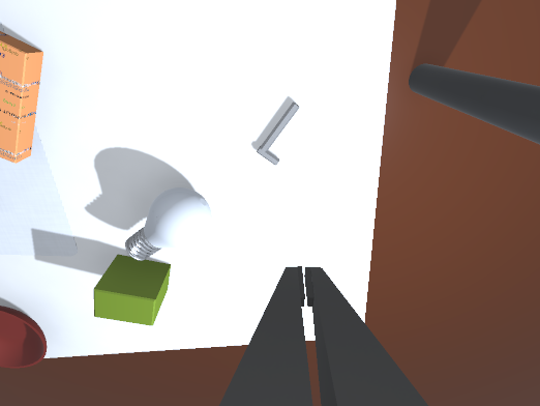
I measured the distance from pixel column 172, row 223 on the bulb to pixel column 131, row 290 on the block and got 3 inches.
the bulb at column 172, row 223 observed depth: 8 inches
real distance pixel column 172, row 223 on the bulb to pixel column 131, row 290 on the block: 3 inches
